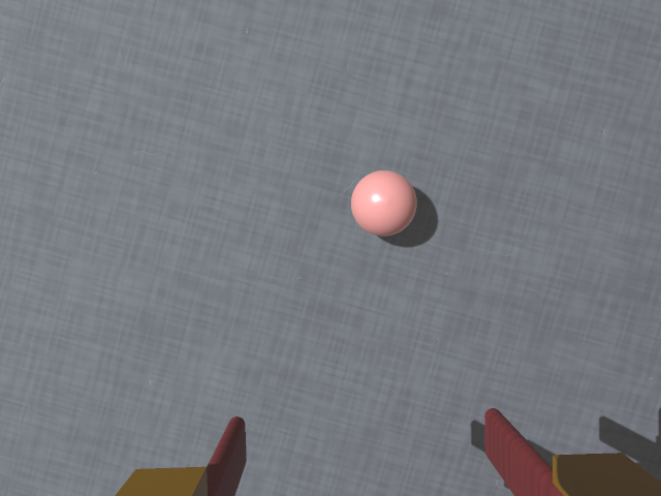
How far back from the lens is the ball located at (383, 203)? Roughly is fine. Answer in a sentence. It's about 28 centimeters away.
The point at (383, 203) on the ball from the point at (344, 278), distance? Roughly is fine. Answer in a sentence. I get 7 centimeters.
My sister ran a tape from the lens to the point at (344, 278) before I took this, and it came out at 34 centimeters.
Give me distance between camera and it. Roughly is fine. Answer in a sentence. It's 34 centimeters away.
